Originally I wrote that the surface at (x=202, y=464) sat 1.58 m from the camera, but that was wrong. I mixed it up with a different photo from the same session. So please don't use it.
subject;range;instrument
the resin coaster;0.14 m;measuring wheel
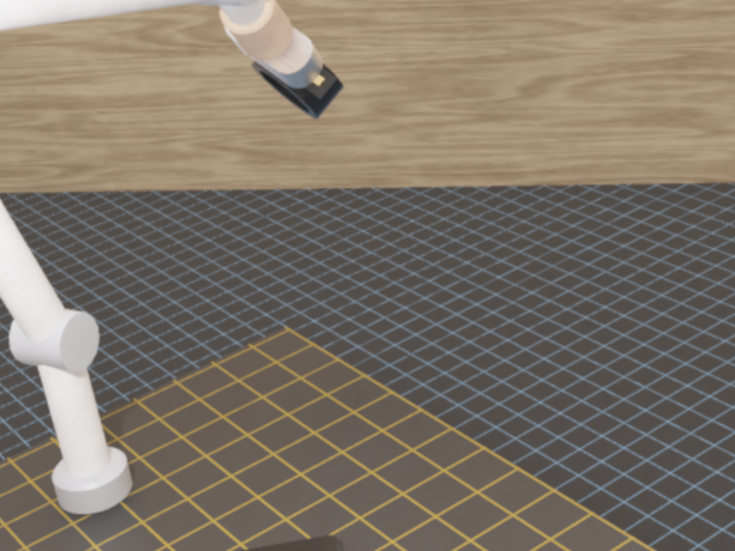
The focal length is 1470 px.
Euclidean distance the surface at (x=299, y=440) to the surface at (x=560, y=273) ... 1.74 m
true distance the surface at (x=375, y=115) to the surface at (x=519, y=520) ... 2.35 m
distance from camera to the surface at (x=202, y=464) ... 1.48 m
